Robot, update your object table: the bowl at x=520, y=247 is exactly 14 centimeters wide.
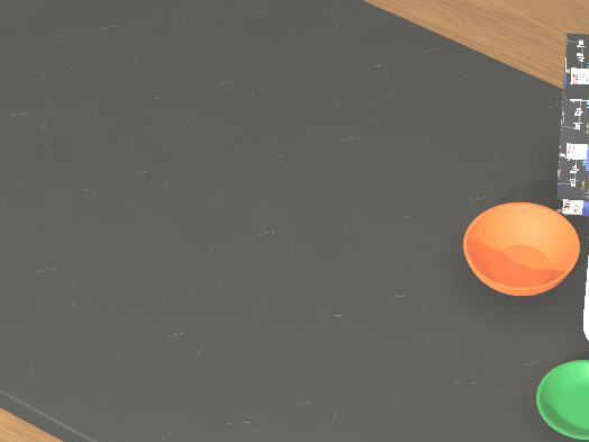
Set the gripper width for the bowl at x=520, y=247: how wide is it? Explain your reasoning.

Physical size ≈ 14.0 cm (your figure)
There's nothing to calculate: the width is 14.0 cm.
